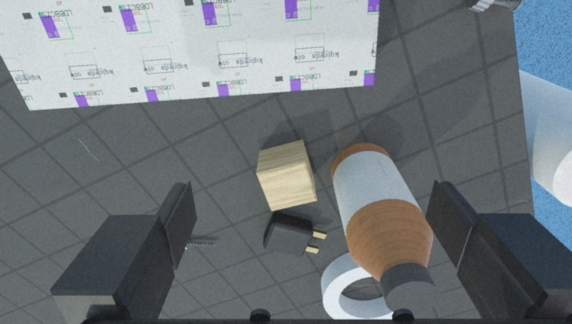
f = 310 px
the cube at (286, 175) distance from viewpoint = 25.1 centimeters
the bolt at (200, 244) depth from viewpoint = 33.5 centimeters
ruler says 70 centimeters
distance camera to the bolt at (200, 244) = 70 centimeters
